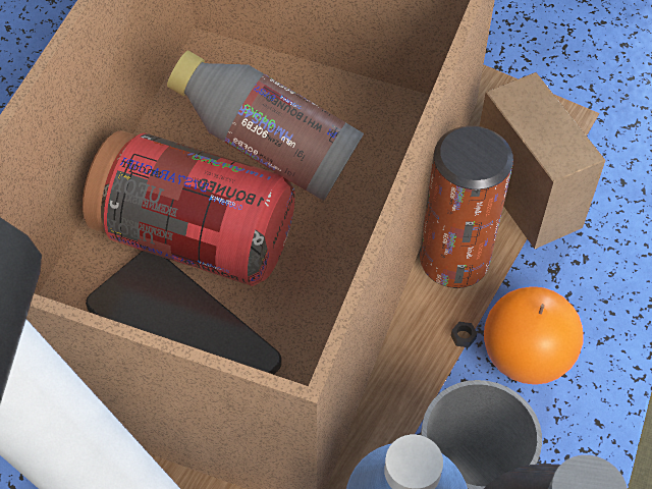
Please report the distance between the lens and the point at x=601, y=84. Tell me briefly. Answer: The point at x=601, y=84 sits 991mm from the camera.
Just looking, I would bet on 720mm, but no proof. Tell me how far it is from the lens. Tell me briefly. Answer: The distance from the camera to the point at x=601, y=84 is 991mm.
